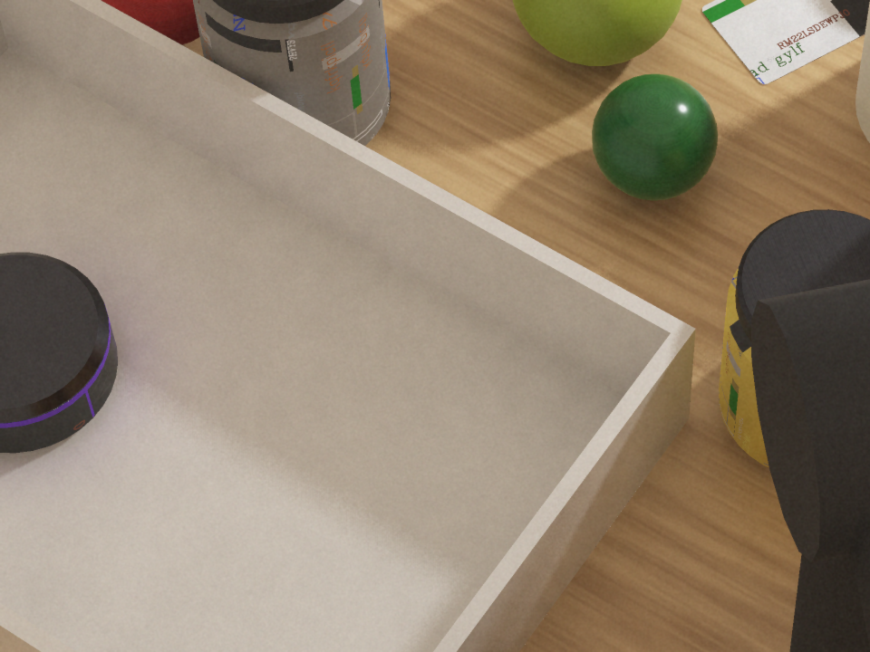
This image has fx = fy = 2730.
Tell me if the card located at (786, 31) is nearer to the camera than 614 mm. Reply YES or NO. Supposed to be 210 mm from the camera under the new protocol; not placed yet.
NO.
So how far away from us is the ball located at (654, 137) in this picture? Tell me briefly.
About 1199 mm.
